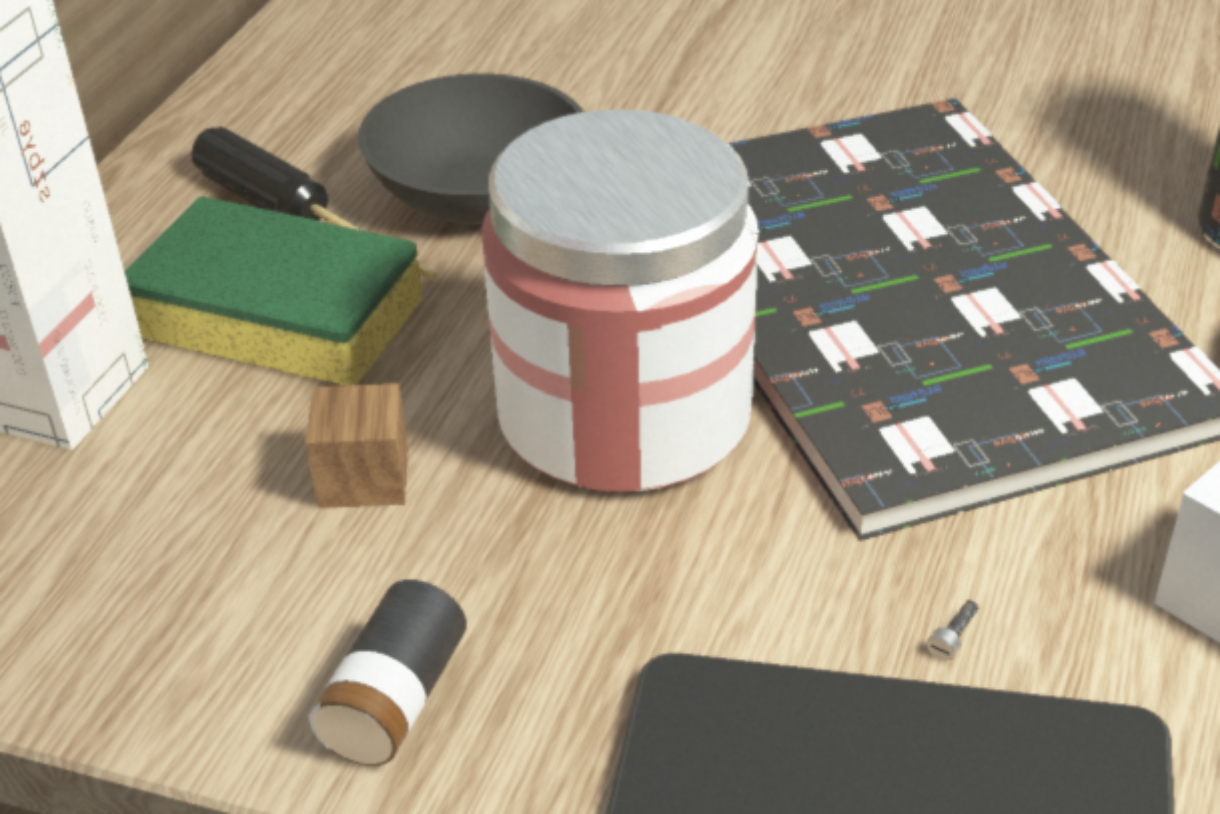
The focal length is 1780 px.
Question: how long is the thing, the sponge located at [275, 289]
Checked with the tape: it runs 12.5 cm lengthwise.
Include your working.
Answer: Physical size = 12.5 cm (as stated)
No estimate is needed, so the answer is 12.5 cm.
